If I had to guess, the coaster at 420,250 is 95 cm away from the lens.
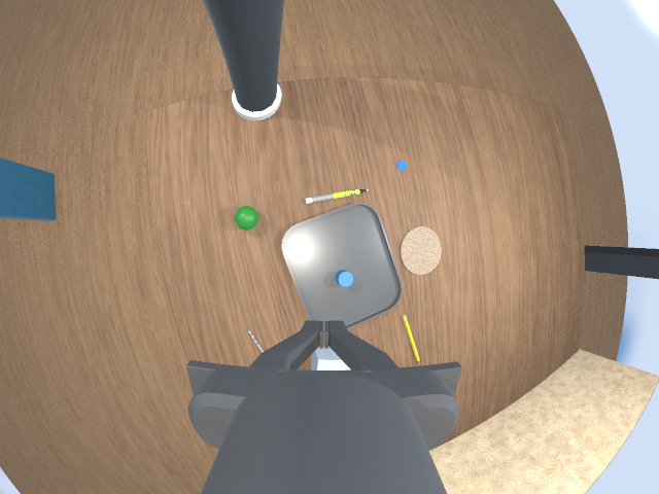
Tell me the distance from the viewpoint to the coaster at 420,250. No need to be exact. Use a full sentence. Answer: Relative to the camera, the coaster at 420,250 sits at a depth of 51 cm.
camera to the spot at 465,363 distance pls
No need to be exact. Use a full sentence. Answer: The camera is separated from the spot at 465,363 by 55 cm.
